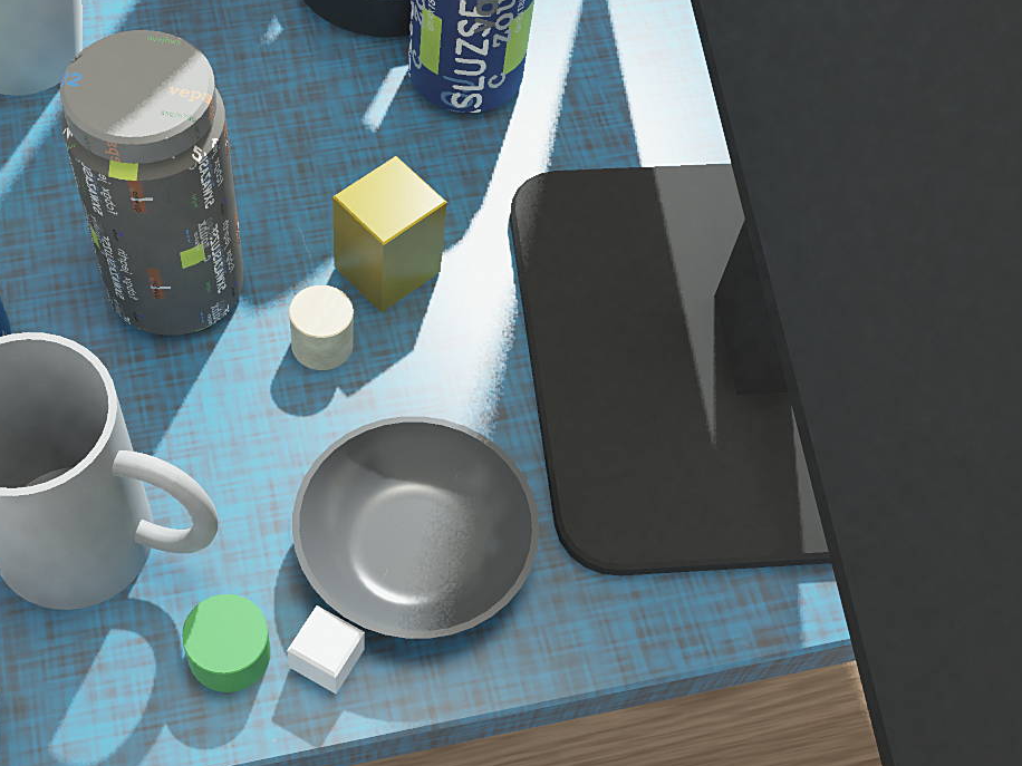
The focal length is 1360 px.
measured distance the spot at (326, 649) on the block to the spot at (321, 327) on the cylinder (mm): 152
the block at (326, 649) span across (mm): 26
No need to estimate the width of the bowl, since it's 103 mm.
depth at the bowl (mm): 591
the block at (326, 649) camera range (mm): 543
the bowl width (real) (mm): 103
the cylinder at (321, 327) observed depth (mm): 611
